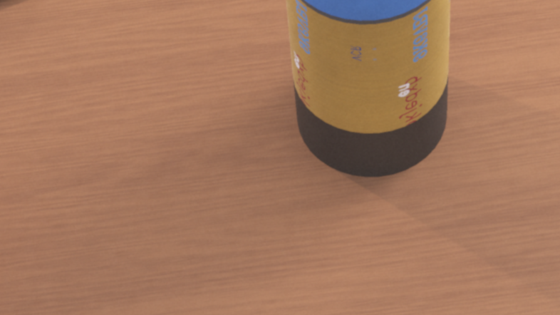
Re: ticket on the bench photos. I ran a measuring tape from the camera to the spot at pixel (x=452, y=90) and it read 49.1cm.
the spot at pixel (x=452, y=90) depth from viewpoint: 49.1cm.
